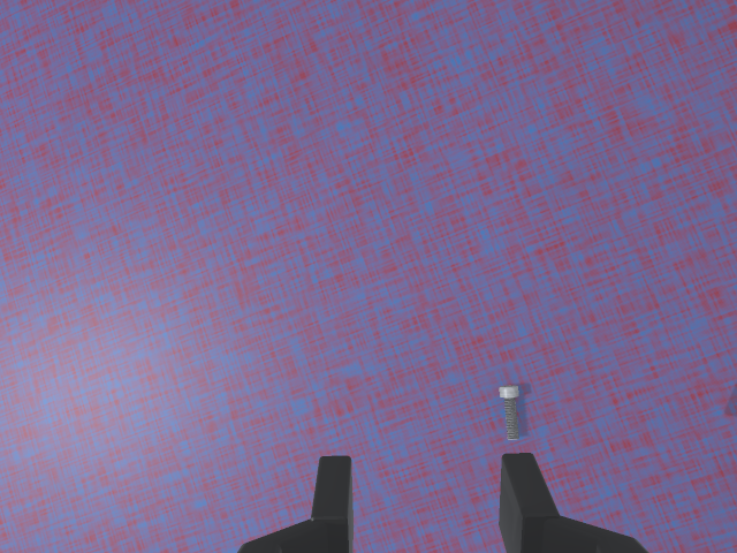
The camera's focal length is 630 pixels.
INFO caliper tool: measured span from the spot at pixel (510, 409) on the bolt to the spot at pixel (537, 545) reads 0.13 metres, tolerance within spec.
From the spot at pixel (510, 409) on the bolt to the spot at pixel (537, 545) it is 0.13 metres.
